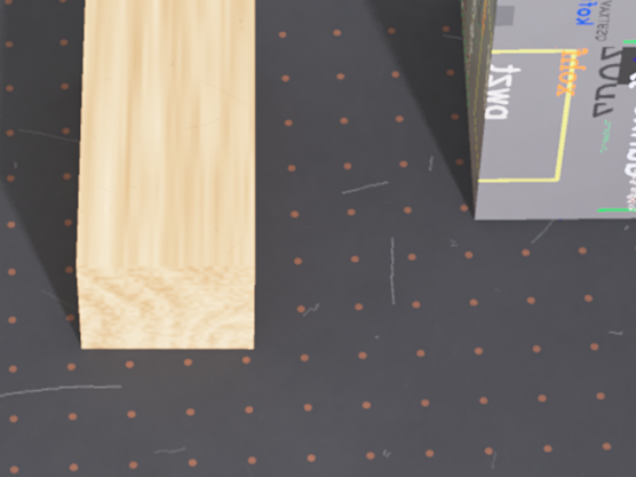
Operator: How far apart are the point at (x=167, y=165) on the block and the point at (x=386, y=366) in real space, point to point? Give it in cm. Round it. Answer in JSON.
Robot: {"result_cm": 7}
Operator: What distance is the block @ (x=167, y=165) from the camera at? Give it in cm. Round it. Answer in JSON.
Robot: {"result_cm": 86}
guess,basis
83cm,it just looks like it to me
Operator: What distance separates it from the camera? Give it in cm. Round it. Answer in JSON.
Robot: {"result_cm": 86}
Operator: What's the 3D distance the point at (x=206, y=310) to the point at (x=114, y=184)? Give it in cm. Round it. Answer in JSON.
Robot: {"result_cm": 4}
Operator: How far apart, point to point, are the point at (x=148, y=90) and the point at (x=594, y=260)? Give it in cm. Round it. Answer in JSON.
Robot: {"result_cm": 12}
